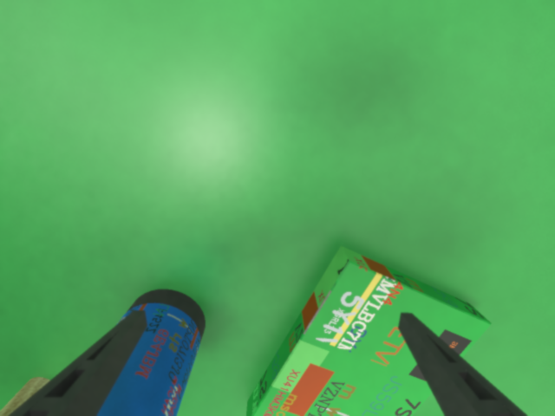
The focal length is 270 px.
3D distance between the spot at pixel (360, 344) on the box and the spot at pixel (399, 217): 8.3 centimetres
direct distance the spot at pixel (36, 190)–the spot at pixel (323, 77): 17.7 centimetres
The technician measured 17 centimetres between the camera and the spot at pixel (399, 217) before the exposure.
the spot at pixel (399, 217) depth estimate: 17 centimetres
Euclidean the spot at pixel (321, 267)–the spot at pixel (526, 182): 13.5 centimetres
